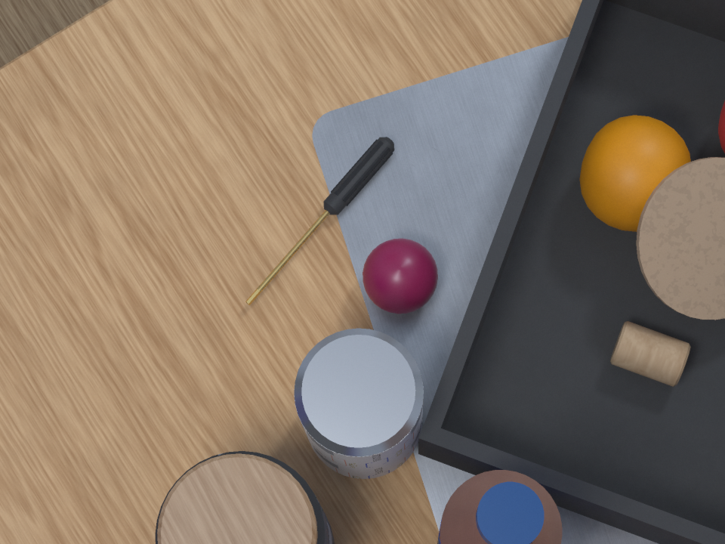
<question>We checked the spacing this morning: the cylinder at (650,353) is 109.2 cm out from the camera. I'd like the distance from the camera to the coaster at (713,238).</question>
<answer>approximately 108.3 cm</answer>
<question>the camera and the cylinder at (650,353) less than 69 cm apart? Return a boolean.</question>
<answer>false</answer>
